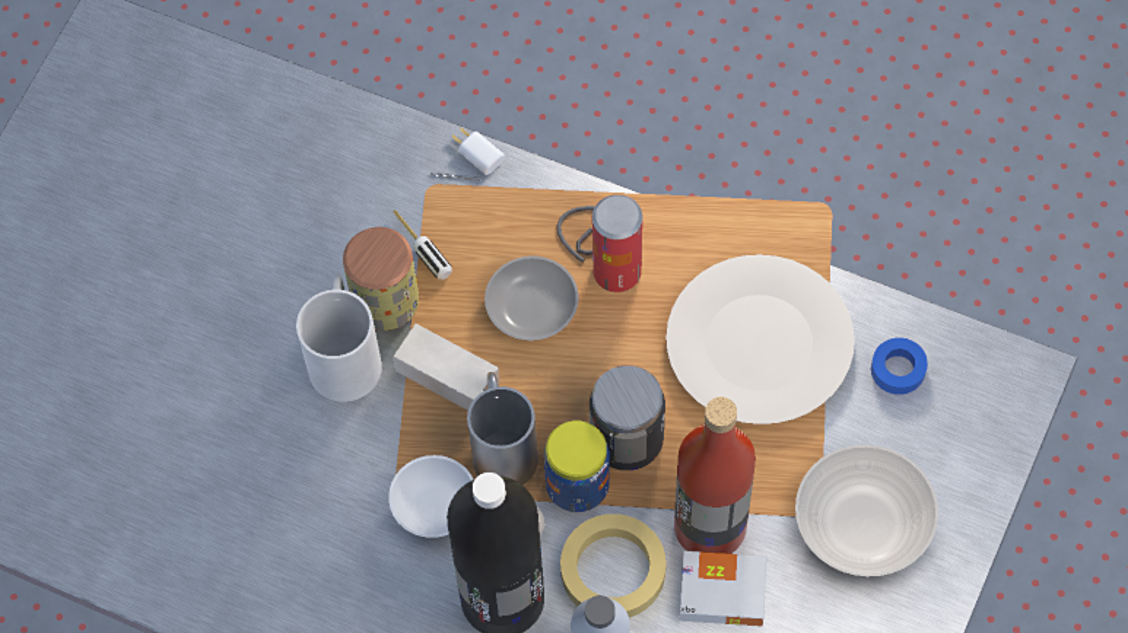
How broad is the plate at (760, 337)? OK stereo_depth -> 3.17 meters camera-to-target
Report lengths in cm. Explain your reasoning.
Depth ≈ 317.0 cm (as stated)
Edge pixels: (667, 339), (854, 339)
Apparent size = 854 - 667 = 187 px
Focal length ≈ 2540 px
Actual size = depth * apparent size / focal length = 317.0 * 187 / 2540 = 23.3 cm
